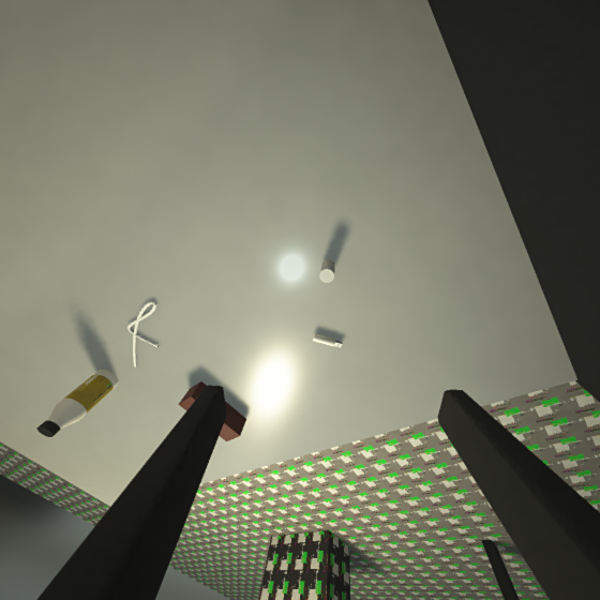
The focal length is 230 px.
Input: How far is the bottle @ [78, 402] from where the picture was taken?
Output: around 46.1 centimeters
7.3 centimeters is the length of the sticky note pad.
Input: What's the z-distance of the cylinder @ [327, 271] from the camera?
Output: around 29.8 centimeters
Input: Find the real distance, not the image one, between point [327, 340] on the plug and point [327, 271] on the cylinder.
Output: around 13.2 centimeters
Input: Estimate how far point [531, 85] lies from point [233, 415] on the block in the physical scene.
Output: around 61.5 centimeters
